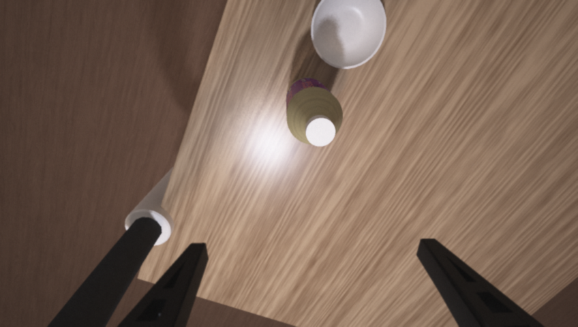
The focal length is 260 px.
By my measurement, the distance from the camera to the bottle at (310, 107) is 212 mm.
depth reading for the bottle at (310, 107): 212 mm.
